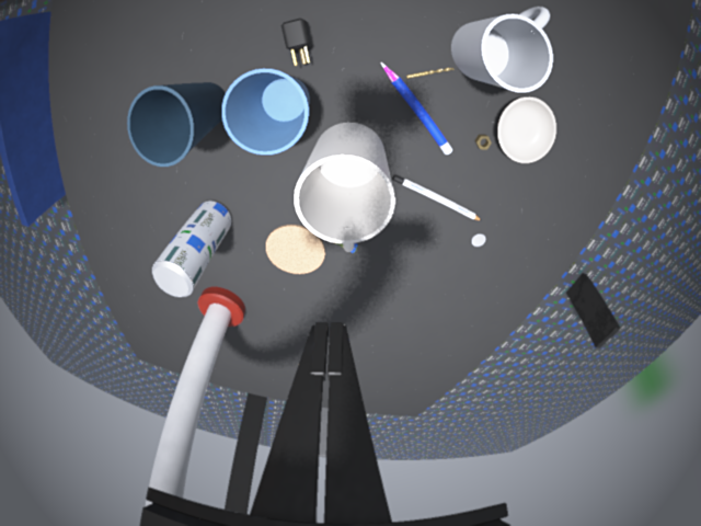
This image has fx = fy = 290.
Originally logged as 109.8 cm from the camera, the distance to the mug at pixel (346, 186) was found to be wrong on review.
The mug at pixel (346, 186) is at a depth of 33.6 cm.
